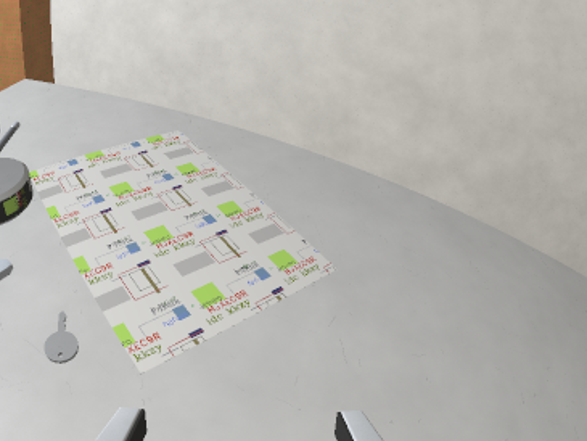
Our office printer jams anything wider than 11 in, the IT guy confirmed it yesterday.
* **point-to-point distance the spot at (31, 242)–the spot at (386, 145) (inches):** 20.1
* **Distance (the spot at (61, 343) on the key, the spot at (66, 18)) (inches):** 25.5
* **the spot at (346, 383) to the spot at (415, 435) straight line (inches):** 2.7
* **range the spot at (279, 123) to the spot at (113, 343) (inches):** 18.5
